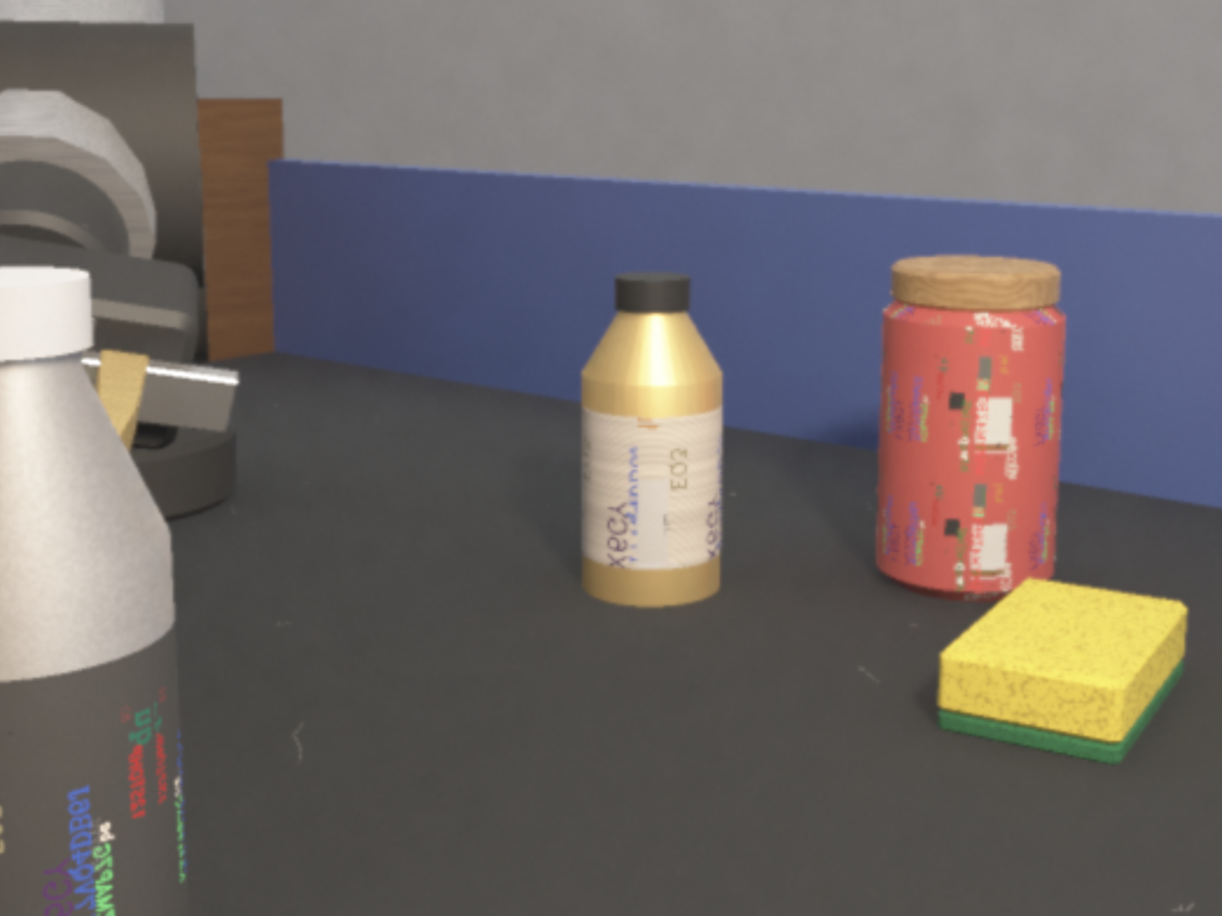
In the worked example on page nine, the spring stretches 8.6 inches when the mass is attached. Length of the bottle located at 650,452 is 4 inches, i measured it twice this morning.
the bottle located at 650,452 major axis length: 4 inches.
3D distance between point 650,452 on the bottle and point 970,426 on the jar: 4 inches.
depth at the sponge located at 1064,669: 16 inches.
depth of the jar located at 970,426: 20 inches.
